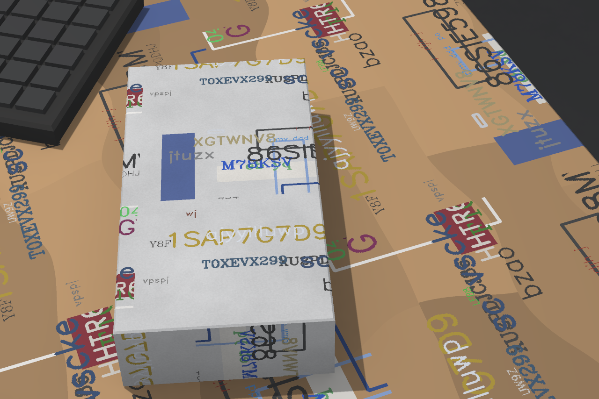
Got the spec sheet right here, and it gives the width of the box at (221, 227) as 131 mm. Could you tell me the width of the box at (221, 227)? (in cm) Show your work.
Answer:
Actual size = 13.1 cm (as stated)
There's nothing to calculate: the width is 13.1 cm.
